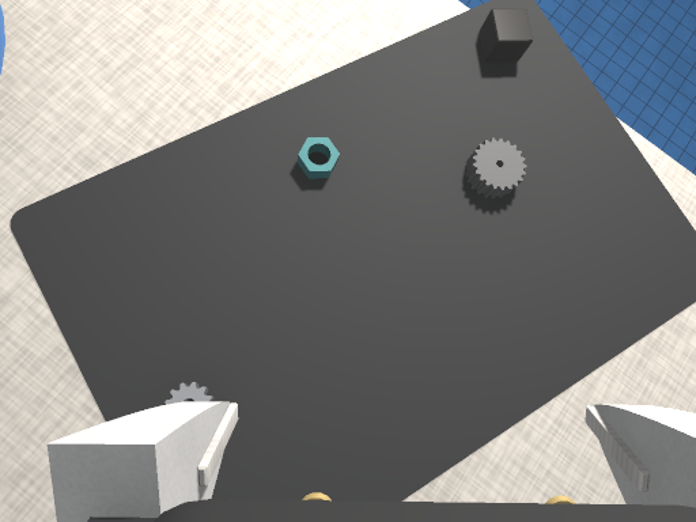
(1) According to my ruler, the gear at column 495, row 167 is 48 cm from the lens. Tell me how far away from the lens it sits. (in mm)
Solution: 480 mm
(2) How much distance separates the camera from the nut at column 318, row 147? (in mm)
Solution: 476 mm
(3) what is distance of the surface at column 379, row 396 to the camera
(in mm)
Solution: 441 mm
